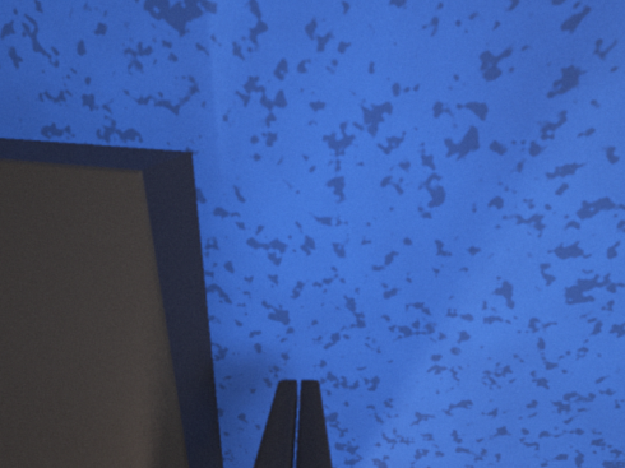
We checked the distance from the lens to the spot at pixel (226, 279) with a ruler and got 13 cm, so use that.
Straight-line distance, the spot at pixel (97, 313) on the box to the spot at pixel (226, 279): 4 cm.
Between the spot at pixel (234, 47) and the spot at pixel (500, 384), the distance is 14 cm.
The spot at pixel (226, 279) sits 13 cm from the camera.
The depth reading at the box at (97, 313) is 11 cm.
